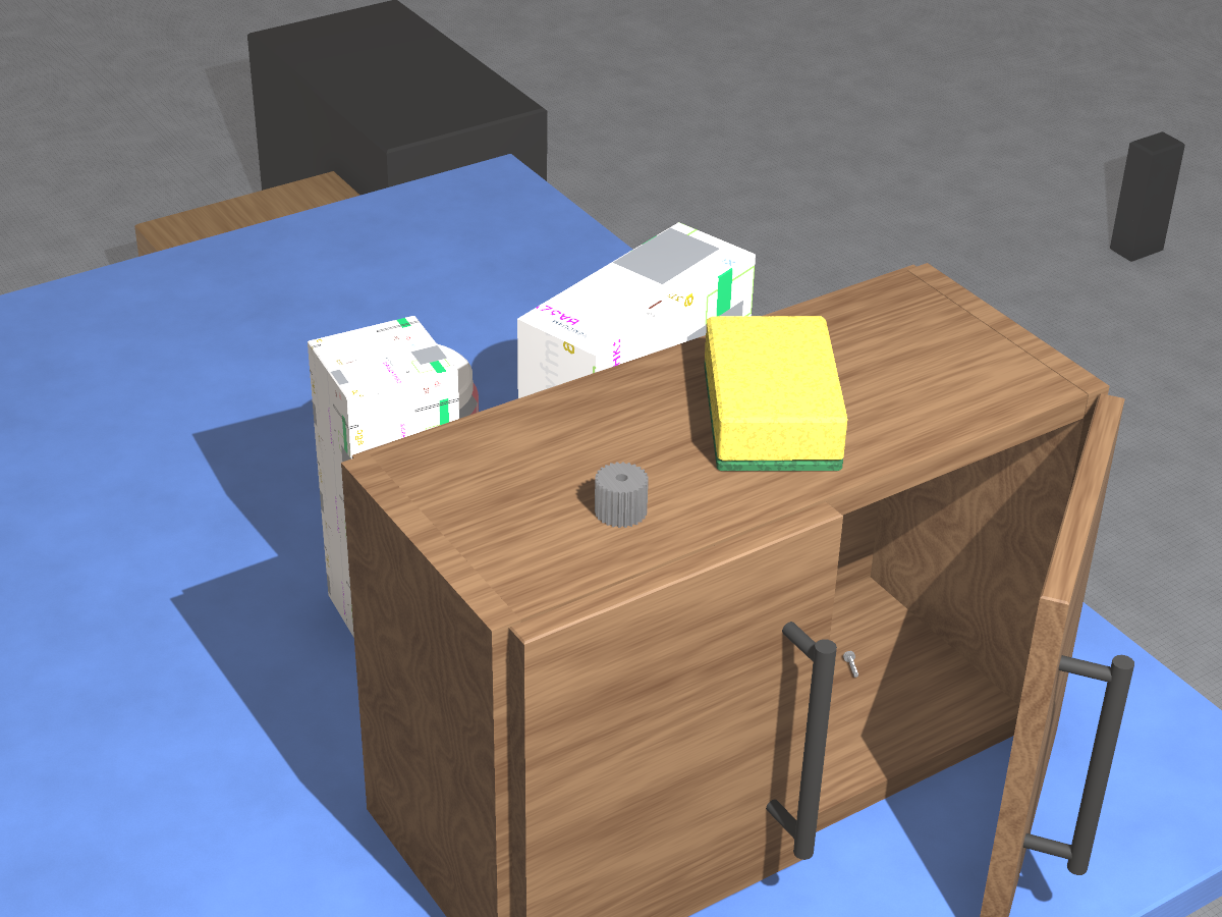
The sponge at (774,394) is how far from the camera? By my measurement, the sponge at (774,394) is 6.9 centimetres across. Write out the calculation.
Physical size = 6.9 cm, as given
Opposite edges: (708, 393), (841, 393)
Size in pixels = 841 − 708 = 133 px
Focal length ≈ 2010 px
Distance from the camera = focal length × physical size ÷ size in pixels = 2010 × 6.9 ÷ 133 = 104.3 cm
